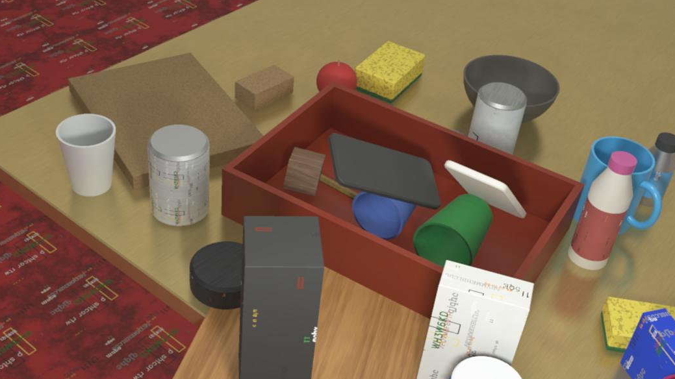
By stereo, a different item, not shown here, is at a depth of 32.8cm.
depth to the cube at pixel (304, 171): 114.2cm
